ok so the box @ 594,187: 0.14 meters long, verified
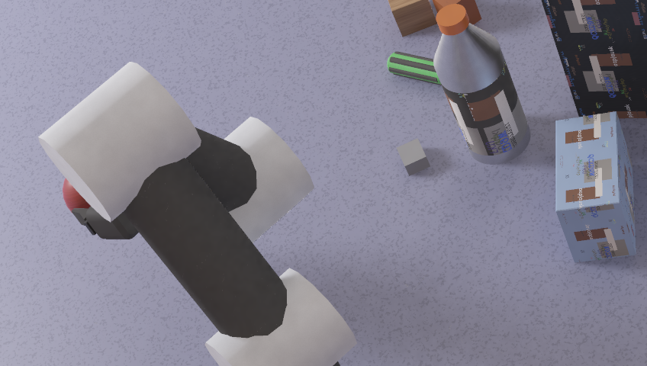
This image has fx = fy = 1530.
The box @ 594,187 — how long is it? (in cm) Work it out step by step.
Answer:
Actual span = 14.0 cm (as stated)
Answer: 14.0 cm
